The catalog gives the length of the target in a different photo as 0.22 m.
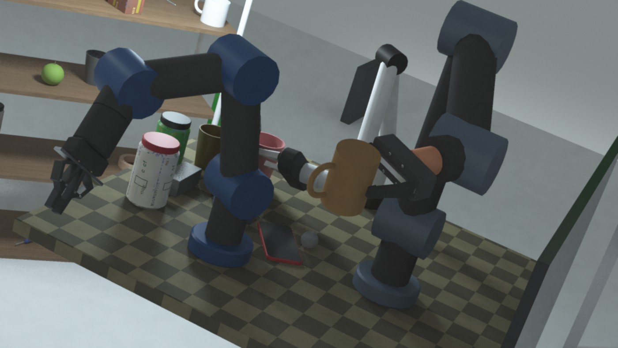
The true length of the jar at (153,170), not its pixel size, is 0.16 m.
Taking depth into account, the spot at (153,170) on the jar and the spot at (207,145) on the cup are 0.29 m apart.
